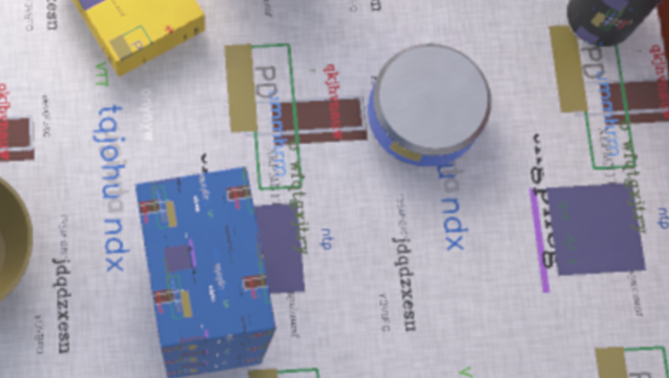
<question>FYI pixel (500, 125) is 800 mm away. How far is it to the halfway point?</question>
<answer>Going by the figure you gave, it's 400 mm.</answer>
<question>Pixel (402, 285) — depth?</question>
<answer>That's 758 mm.</answer>
